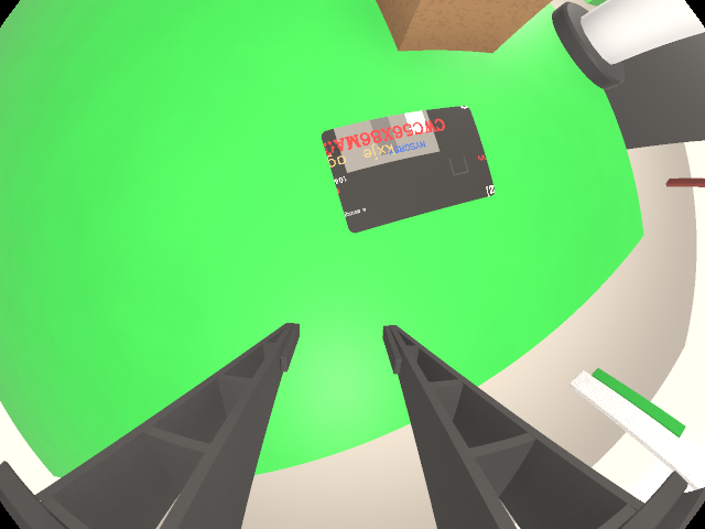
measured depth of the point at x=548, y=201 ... 135 millimetres
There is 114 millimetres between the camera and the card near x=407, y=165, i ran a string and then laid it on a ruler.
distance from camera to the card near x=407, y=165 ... 114 millimetres
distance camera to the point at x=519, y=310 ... 132 millimetres
